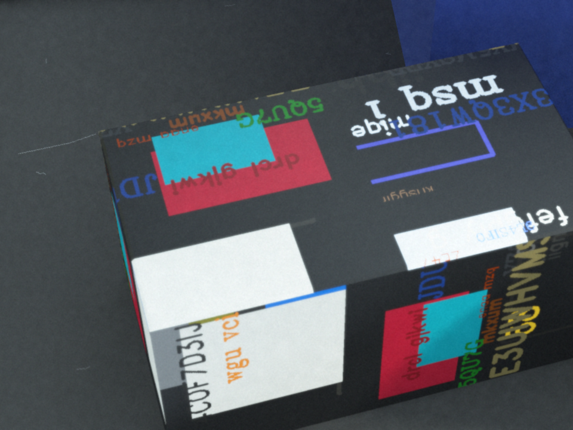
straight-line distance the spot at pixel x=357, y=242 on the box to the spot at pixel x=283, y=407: 5.9 centimetres
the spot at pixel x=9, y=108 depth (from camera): 45.4 centimetres
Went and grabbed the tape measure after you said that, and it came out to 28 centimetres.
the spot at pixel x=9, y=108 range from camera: 28 centimetres
